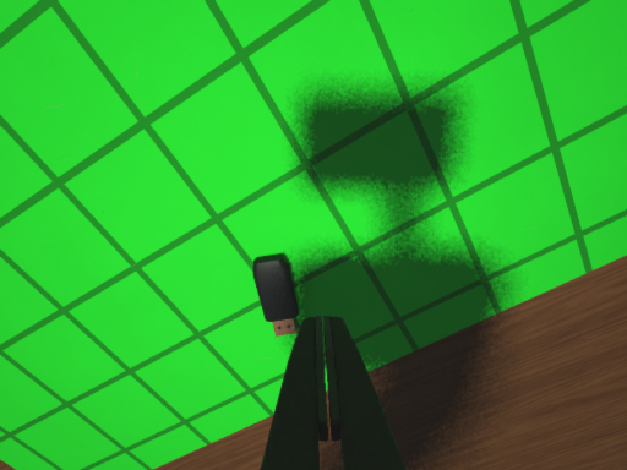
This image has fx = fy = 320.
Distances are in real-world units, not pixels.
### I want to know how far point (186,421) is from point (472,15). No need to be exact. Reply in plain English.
They're about 27 cm apart.

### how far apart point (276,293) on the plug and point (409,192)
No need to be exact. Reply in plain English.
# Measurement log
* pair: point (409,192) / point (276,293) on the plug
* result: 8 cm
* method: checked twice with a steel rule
8 cm, as you mentioned.

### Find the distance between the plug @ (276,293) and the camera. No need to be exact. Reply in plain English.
Depth: 16 cm.

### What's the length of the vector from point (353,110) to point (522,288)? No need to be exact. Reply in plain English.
13 cm

